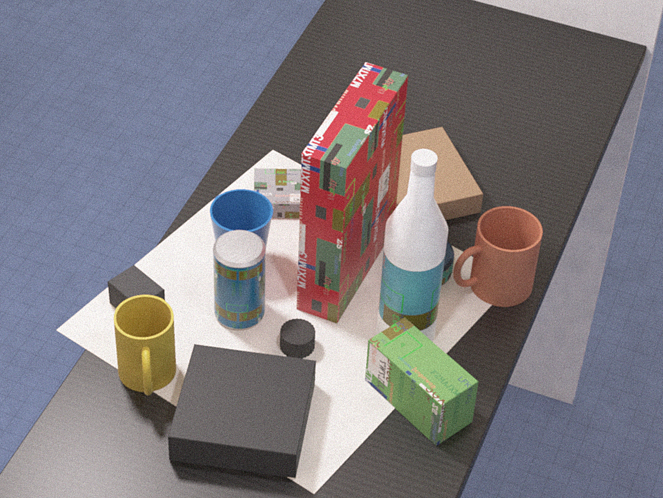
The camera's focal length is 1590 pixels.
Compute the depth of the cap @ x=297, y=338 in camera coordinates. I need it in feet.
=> About 6.6 feet.
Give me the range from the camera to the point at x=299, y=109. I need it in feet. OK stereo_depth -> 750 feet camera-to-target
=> It looks closer to 7.8 feet, so I'd double-check that 750 feet.
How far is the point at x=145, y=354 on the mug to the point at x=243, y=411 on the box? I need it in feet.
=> About 0.4 feet.
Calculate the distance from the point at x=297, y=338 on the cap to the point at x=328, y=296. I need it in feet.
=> About 0.2 feet.
